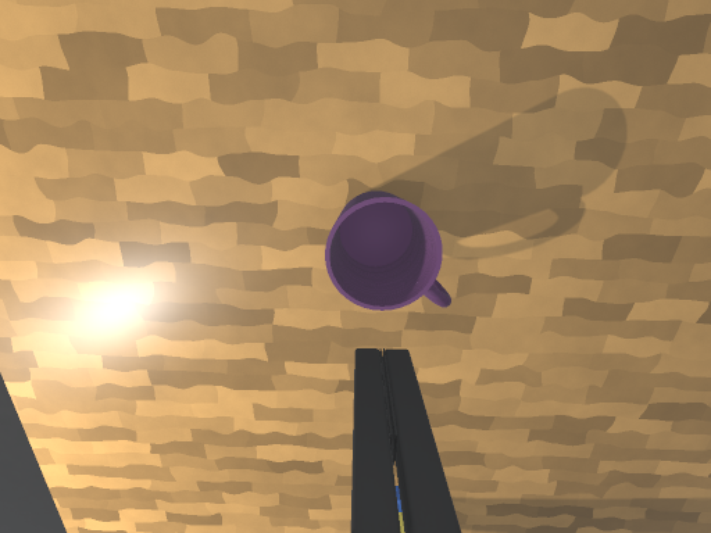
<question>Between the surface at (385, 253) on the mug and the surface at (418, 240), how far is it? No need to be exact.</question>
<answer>2 inches.</answer>
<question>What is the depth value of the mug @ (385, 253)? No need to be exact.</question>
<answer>11 inches.</answer>
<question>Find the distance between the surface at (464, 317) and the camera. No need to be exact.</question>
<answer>11 inches.</answer>
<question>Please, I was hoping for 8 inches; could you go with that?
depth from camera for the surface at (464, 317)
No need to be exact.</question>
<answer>11 inches.</answer>
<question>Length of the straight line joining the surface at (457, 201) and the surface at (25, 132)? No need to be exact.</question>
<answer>15 inches.</answer>
